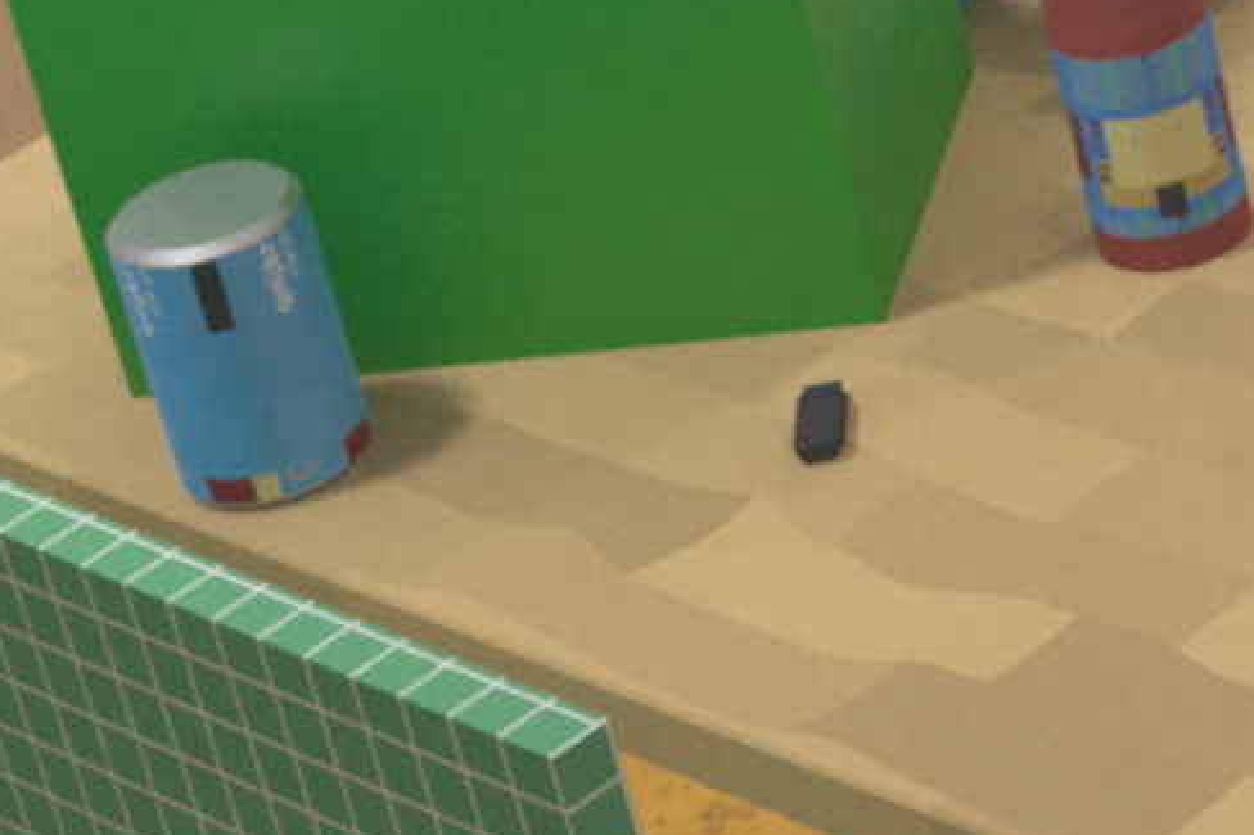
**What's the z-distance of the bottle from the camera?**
2.12 m

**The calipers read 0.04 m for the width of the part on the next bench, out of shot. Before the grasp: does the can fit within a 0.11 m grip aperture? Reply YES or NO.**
YES

